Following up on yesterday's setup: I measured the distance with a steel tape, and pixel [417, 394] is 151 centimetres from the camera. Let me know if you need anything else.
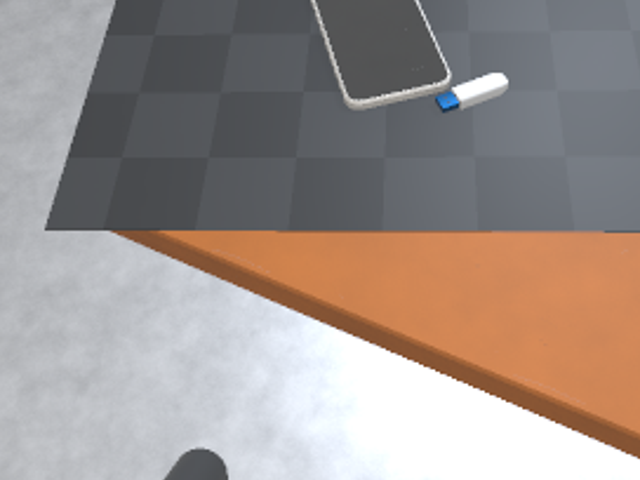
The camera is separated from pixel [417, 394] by 151 centimetres.
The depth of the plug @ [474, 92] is 62 centimetres.
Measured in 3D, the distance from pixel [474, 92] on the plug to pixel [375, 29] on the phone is 12 centimetres.
